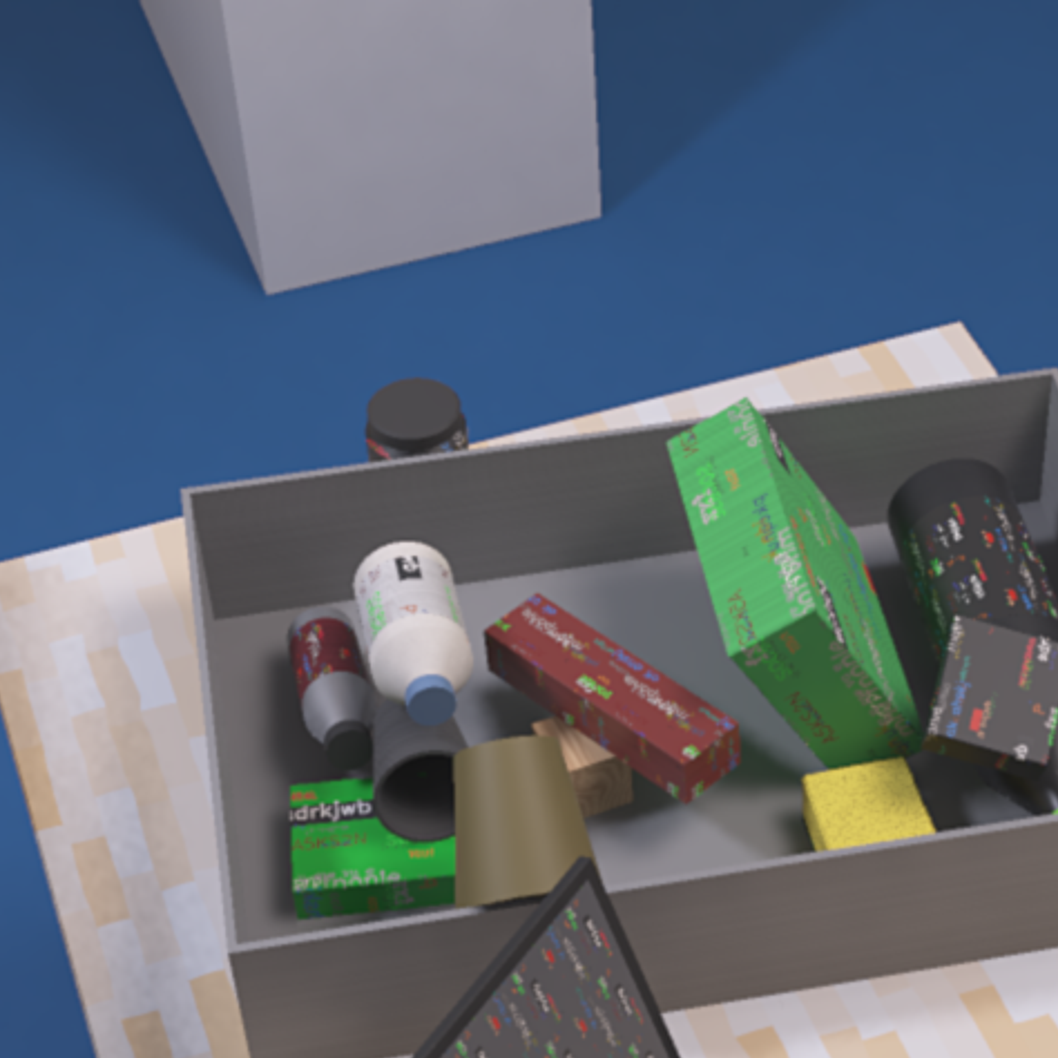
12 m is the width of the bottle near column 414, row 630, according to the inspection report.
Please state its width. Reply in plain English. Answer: 12 m can't be right. It looks like about 0.06 m.
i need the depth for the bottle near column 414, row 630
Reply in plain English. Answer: The depth is 1.72 m.
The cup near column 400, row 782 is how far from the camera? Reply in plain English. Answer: 1.78 m from the camera.
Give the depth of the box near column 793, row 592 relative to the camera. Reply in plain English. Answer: About 1.71 m.
